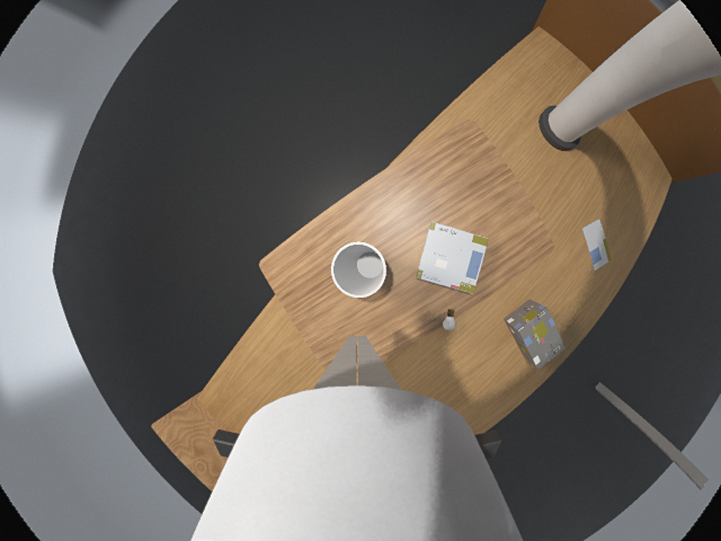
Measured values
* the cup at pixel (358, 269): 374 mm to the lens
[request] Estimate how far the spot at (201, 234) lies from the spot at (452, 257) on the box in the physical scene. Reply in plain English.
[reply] The 3D distance between the spot at (452, 257) on the box and the spot at (201, 234) comes to 1437 mm.
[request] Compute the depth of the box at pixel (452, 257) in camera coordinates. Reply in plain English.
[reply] Measured from the camera, the box at pixel (452, 257) is 333 mm away.
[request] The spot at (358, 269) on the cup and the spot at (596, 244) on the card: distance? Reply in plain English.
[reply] Straight-line distance, the spot at (358, 269) on the cup to the spot at (596, 244) on the card: 398 mm.
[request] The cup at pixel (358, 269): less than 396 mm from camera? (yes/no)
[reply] yes
